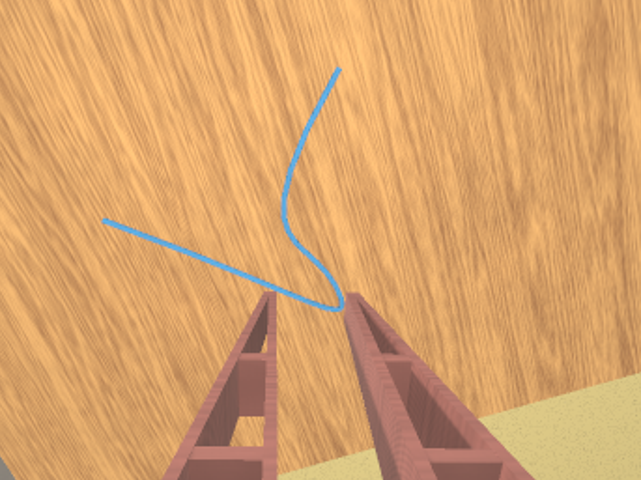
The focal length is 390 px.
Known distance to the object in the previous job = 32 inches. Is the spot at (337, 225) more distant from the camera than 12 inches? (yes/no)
yes
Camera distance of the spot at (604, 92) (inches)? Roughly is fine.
I'd estimate 15 inches.
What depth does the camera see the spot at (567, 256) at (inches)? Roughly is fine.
Approximately 18 inches.
